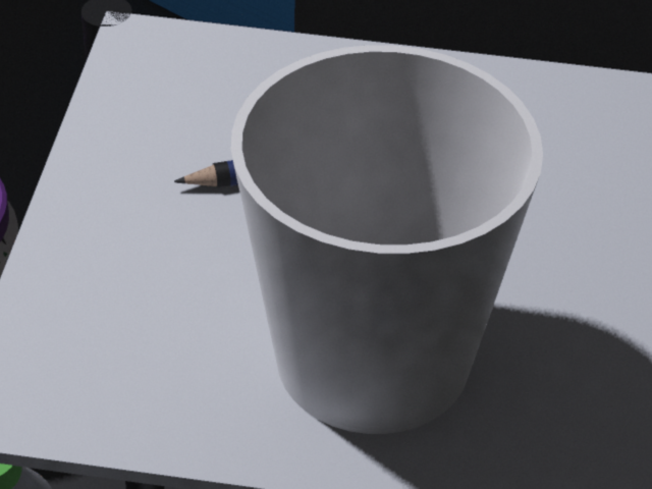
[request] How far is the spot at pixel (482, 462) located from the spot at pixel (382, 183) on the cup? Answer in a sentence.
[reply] They're about 9 centimetres apart.
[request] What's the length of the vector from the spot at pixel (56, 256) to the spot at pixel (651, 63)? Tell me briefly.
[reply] roughly 49.2 centimetres
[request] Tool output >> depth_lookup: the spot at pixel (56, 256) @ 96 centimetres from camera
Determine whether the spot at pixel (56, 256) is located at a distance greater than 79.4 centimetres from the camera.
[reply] Yes.
